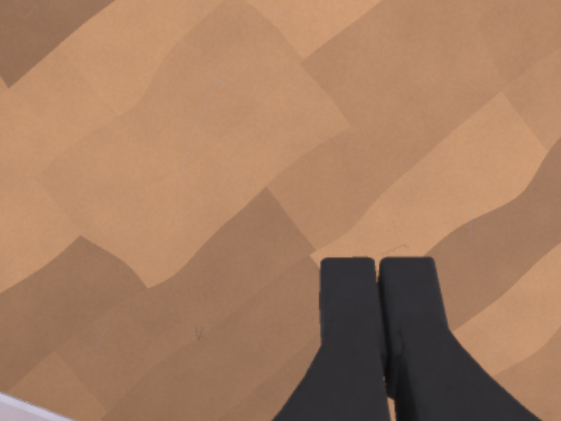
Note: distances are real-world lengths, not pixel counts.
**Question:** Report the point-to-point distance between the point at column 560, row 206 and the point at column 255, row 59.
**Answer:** 8.9 cm

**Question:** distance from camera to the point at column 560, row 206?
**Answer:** 19.6 cm

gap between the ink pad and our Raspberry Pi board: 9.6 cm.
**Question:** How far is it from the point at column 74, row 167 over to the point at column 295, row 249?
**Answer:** 5.9 cm

